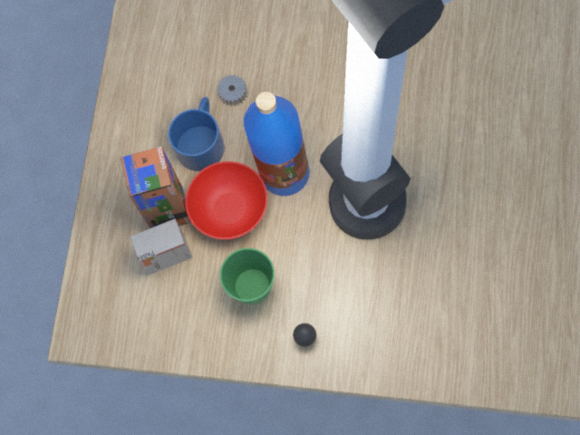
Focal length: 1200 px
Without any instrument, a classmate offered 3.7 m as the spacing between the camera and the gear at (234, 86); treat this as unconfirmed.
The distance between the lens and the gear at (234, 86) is 2.2 m.
